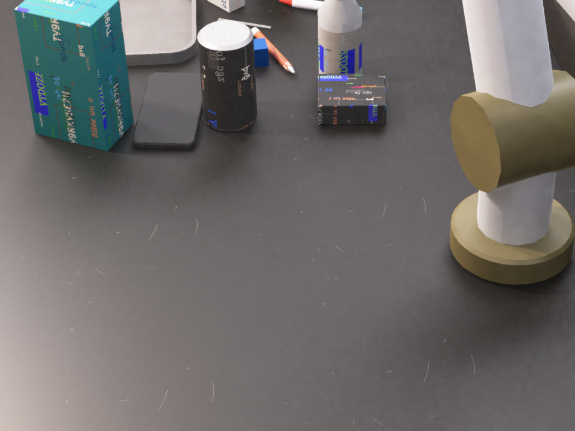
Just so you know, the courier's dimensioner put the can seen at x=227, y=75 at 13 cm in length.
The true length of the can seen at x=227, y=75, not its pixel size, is 13 cm.
